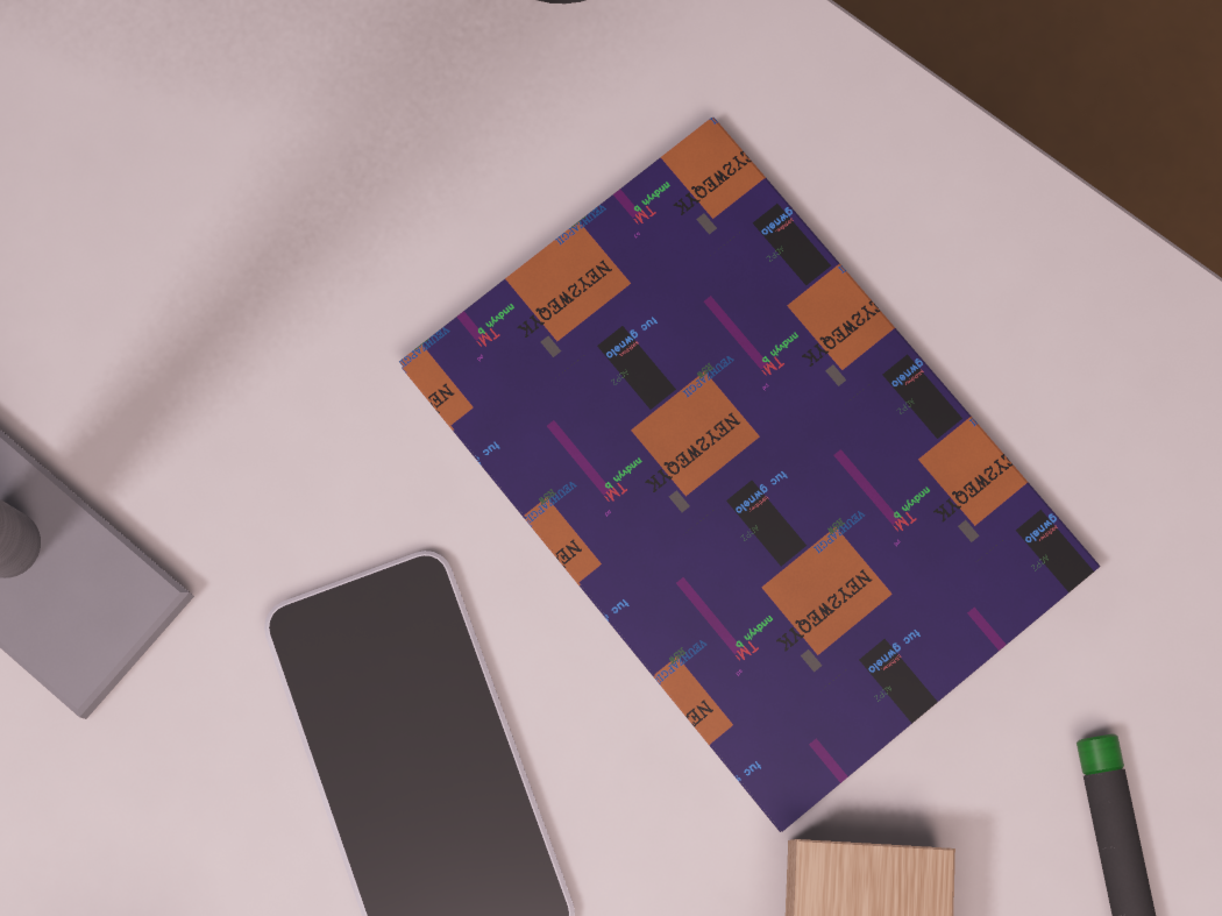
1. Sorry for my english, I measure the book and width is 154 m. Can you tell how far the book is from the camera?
808 millimeters
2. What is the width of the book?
It looks closer to 154 millimeters, so I'd double-check that 154 m.
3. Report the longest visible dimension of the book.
224 millimeters
